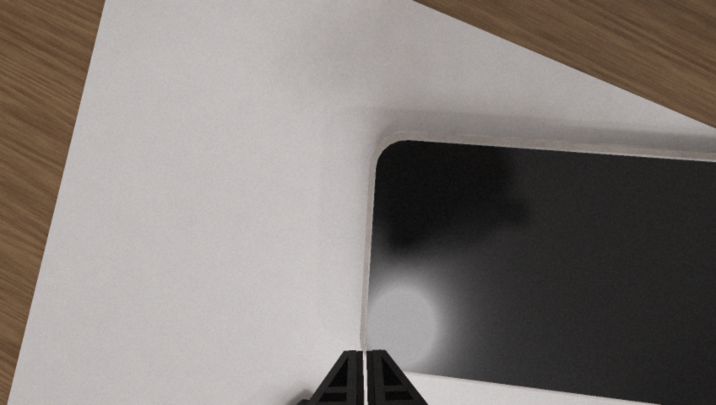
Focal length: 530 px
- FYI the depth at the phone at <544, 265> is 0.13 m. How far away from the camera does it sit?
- From what you told me, 0.13 m.
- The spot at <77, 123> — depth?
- The camera is 0.148 m from the spot at <77, 123>.
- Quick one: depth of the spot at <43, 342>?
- The depth is 0.168 m.
